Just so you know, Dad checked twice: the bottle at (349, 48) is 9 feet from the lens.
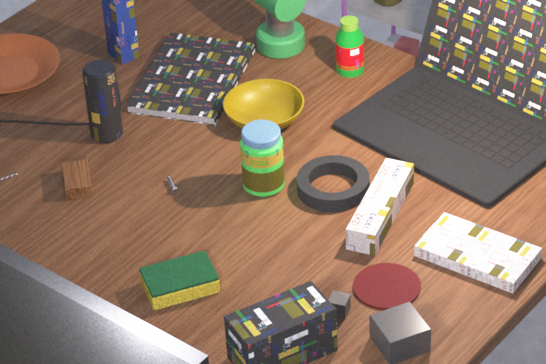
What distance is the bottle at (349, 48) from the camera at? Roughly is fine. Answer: 9 feet
